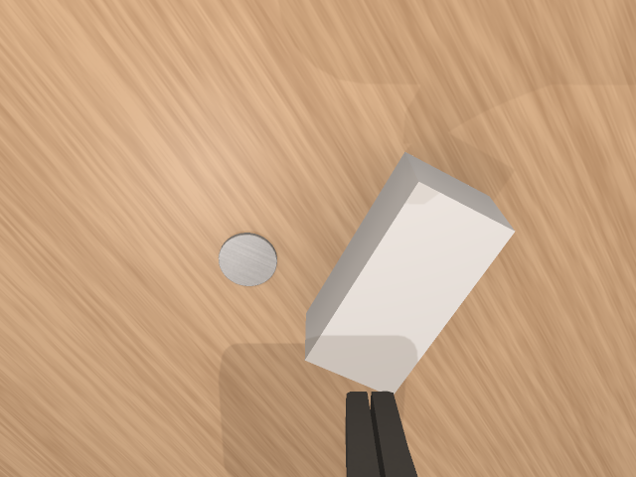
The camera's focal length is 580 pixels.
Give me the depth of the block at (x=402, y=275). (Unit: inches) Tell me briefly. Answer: Approximately 7.2 in.
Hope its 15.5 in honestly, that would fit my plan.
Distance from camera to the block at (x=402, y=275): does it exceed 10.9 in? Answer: no
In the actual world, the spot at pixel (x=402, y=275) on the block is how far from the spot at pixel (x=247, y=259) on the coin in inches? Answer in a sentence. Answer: The distance is about 2.4 in.
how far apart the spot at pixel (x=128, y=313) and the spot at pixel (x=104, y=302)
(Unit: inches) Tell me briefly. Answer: 0.4 in or so.
